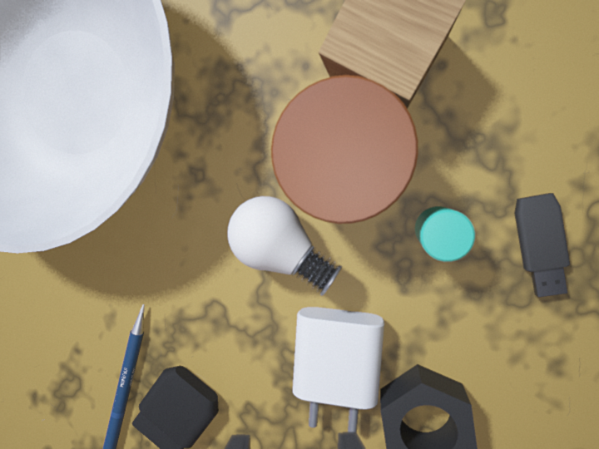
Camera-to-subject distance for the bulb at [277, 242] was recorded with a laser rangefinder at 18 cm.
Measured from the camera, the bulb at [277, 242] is 18 cm away.
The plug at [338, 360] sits 19 cm from the camera.
